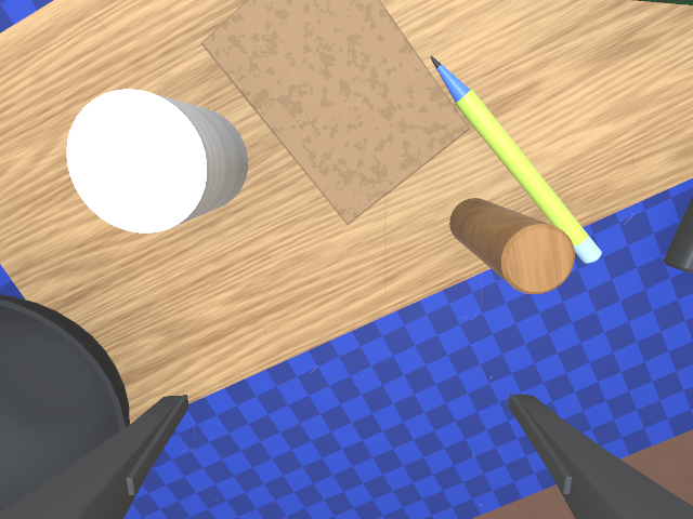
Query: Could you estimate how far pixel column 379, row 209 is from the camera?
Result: 22 centimeters
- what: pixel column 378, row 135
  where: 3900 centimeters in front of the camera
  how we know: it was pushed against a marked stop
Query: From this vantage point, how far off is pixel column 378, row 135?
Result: That 3900 centimeters doesn't fit this picture. I'd estimate 18.2 centimeters.
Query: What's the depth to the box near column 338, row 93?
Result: 17.8 centimeters
